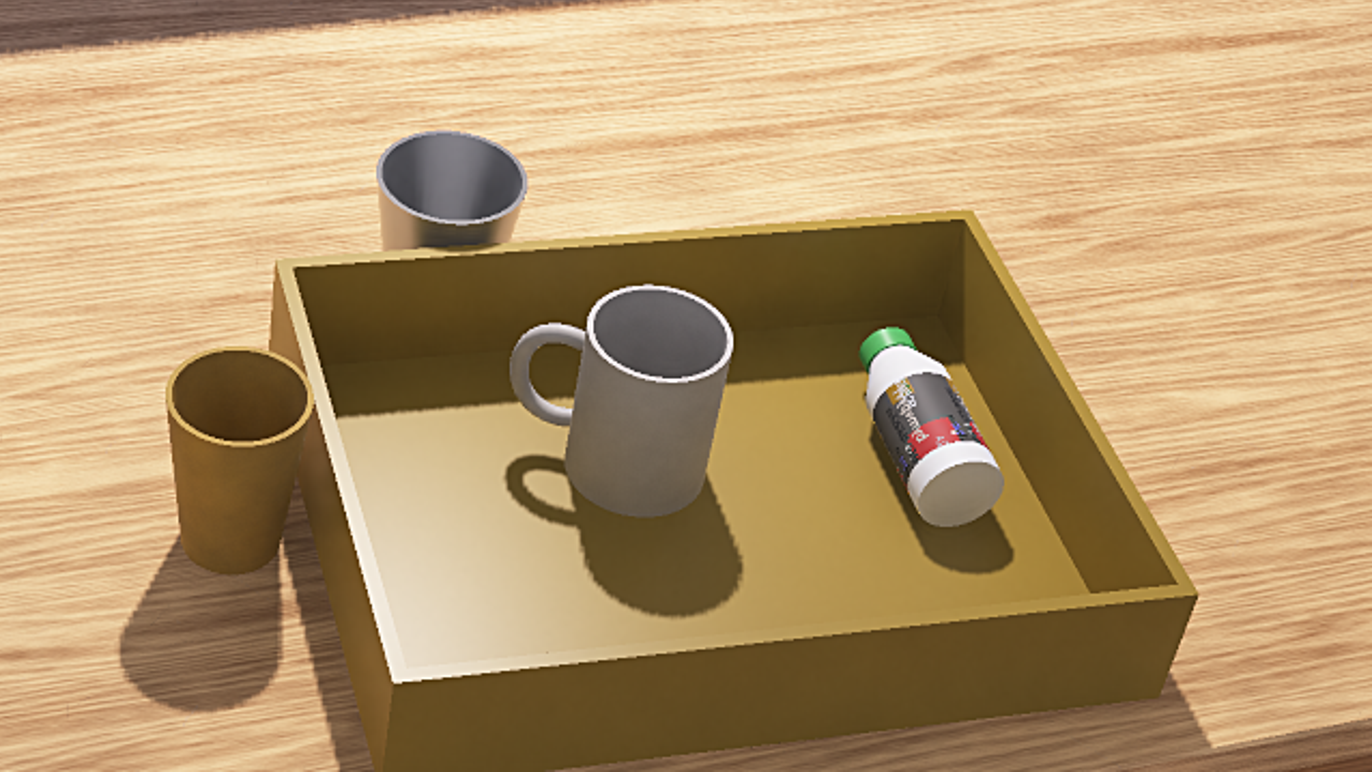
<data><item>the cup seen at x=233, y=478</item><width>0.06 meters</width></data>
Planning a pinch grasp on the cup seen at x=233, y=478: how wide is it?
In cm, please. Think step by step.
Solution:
True span ~ 6.0 cm (your figure)
Answer: 6.0 cm
